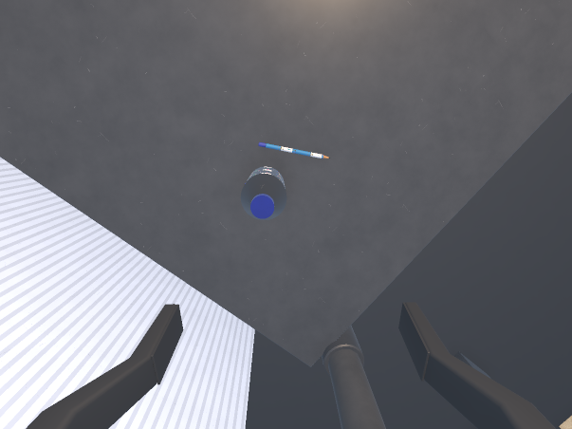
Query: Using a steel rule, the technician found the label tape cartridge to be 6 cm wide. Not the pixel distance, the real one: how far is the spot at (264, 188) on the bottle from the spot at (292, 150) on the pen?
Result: 17.8 cm
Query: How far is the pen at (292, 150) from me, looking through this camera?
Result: 59.2 cm
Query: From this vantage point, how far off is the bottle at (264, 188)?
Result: 43.9 cm
